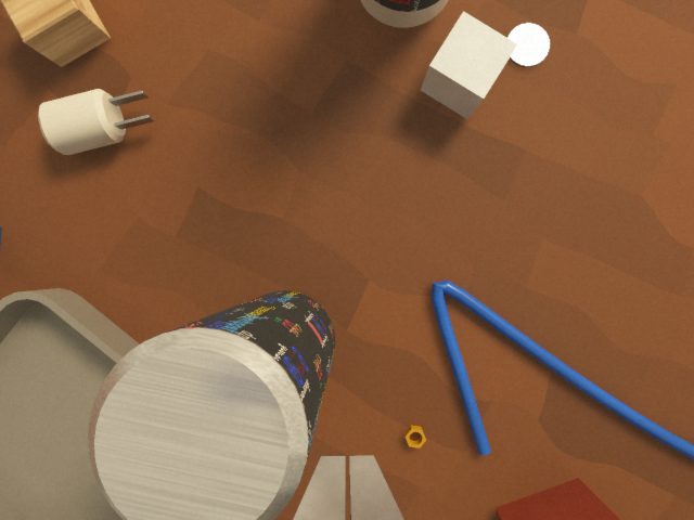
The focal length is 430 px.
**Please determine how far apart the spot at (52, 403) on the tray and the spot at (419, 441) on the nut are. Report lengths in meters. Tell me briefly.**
Around 0.198 m, point to point.

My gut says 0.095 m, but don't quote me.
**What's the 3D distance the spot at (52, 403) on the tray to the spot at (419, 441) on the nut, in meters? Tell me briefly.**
Somewhere around 0.198 m.

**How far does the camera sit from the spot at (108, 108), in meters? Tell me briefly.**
Around 0.22 m.

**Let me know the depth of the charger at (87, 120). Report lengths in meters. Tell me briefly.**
Maybe 0.213 m.

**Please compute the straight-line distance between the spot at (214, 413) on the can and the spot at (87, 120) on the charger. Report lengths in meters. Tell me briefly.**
Roughly 0.181 m.

